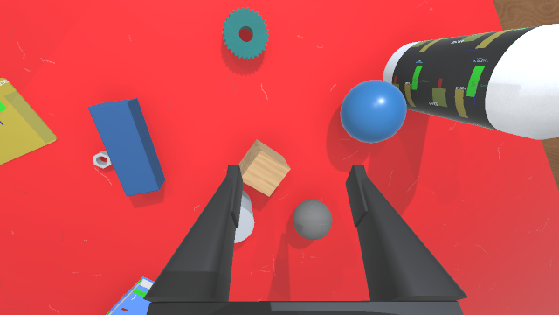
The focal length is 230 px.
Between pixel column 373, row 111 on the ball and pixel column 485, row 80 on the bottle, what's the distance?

The Euclidean distance from pixel column 373, row 111 on the ball to pixel column 485, row 80 on the bottle measures 2.7 inches.

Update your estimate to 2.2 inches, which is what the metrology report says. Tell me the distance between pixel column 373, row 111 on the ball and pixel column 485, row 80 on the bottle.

The direct distance between pixel column 373, row 111 on the ball and pixel column 485, row 80 on the bottle works out to 2.2 inches.

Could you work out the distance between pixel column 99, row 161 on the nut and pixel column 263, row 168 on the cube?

Measured point to point, pixel column 99, row 161 on the nut and pixel column 263, row 168 on the cube are 4.6 inches apart.

